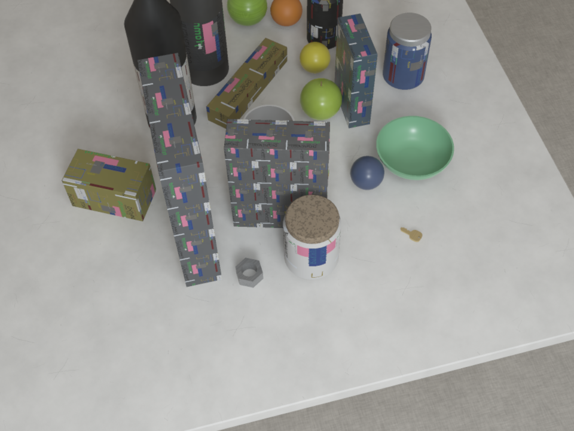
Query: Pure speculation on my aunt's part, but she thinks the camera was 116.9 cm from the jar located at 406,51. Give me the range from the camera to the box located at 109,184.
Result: 129.8 cm
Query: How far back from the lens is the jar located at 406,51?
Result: 140.9 cm
